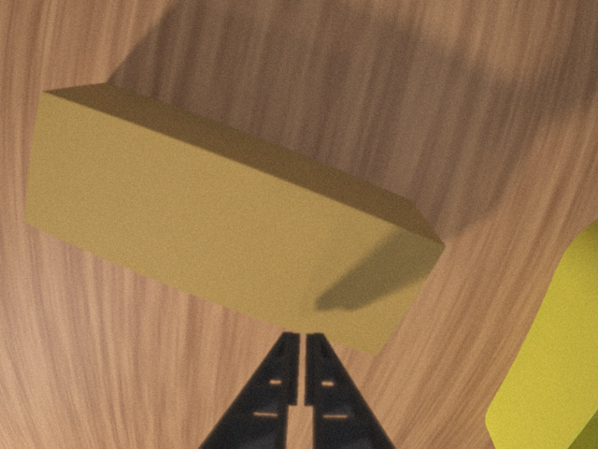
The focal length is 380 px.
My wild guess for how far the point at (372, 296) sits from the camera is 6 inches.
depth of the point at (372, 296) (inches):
4
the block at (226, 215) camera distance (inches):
4
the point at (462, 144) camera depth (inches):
5
